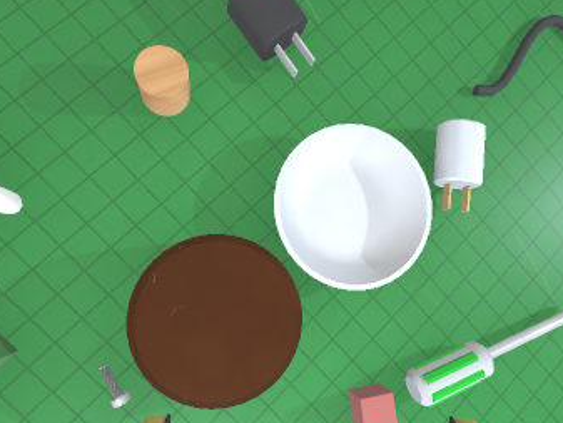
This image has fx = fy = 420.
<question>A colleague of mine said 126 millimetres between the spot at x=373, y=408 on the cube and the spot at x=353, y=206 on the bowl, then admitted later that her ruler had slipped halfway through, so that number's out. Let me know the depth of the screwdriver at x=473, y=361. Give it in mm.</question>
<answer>234</answer>
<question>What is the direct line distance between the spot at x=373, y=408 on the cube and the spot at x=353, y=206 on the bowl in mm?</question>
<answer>115</answer>
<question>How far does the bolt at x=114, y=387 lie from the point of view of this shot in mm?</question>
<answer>210</answer>
